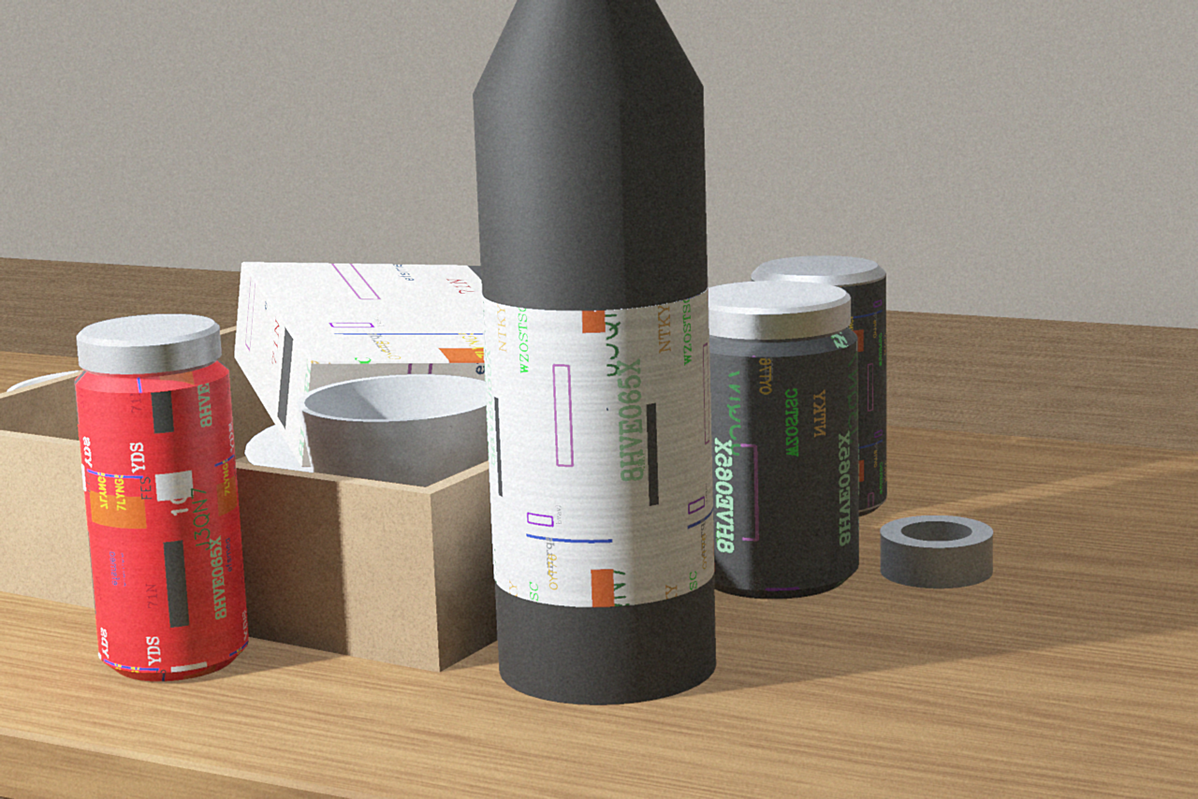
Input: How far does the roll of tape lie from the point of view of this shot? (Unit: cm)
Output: 97.4
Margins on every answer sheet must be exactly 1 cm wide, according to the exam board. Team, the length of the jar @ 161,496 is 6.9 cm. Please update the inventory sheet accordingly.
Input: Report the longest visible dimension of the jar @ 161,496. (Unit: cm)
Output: 6.9
